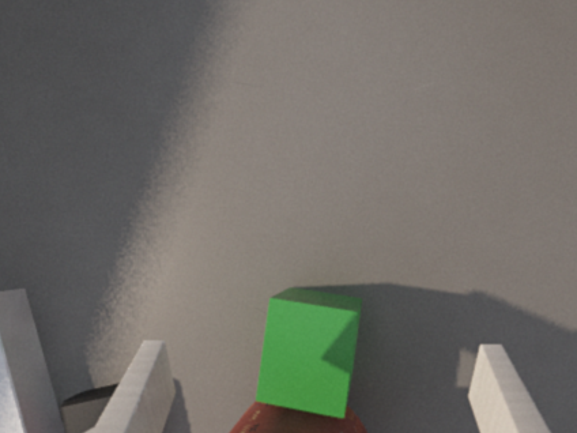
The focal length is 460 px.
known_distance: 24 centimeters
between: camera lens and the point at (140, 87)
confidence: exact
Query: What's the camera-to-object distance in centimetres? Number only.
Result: 24
